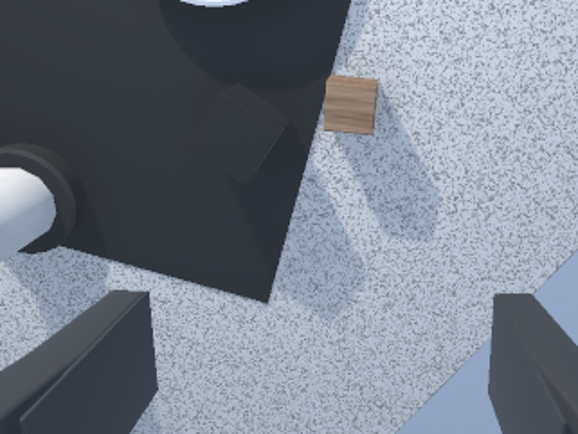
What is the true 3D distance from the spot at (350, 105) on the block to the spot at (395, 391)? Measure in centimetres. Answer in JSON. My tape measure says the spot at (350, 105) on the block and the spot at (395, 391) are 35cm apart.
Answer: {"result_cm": 35}
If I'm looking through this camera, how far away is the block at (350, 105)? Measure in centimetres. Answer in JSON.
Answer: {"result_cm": 48.3}
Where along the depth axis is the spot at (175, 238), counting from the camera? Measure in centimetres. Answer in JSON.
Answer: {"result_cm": 61.3}
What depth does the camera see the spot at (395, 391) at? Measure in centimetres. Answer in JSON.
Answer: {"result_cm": 64.4}
